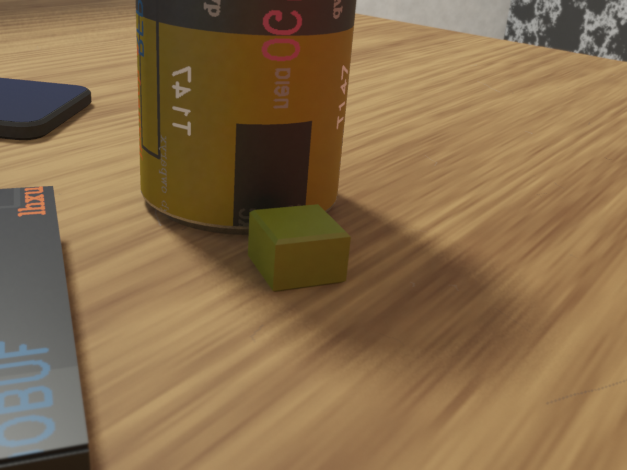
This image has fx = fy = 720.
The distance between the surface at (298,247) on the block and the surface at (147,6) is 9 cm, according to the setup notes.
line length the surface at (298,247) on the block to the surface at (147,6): 9 cm
